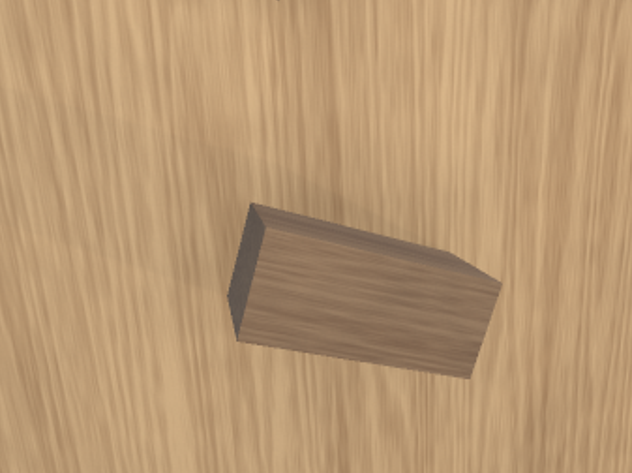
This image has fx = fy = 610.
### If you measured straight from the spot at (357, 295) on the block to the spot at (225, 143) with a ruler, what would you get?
67 millimetres

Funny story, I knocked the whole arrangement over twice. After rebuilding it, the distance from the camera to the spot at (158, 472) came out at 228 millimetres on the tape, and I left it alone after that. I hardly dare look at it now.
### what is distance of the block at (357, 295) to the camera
182 millimetres

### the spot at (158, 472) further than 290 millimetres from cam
No

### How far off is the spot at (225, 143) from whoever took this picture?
208 millimetres

